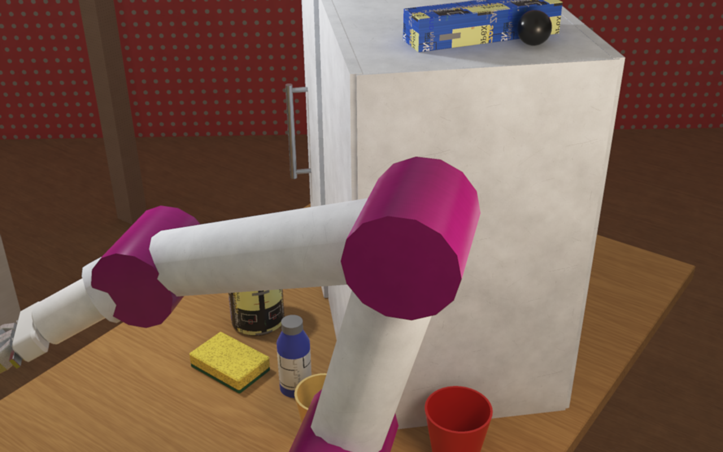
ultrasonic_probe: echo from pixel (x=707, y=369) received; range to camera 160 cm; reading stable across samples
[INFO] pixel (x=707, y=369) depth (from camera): 160 cm
